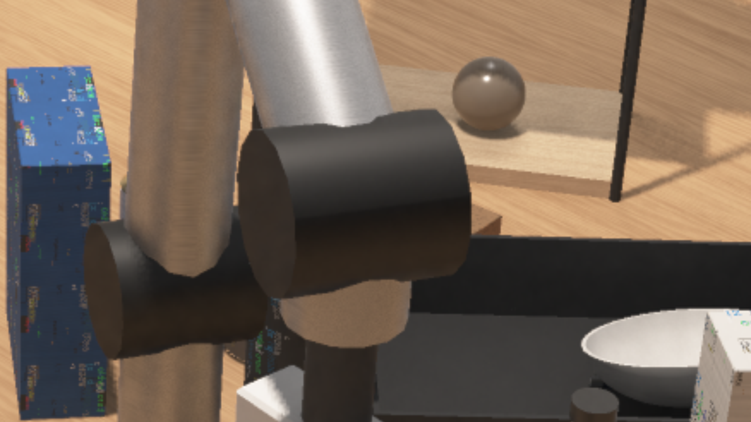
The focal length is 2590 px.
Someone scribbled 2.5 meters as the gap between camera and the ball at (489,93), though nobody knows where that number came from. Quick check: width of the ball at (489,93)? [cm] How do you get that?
Depth ≈ 232.1 cm
Edges: (463, 119), (515, 67)
Apparent size = √((515 − 463)² + (119 − 67)²) = 74 px
True size = depth × apparent size ÷ focal length = 232.1 × 74 ÷ 2590 = 6.6 cm
